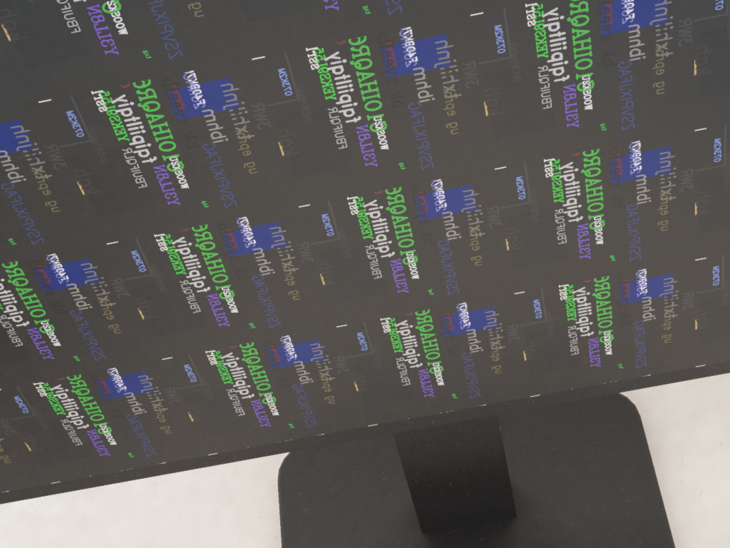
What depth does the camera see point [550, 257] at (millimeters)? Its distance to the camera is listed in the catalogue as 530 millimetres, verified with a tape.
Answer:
530 millimetres
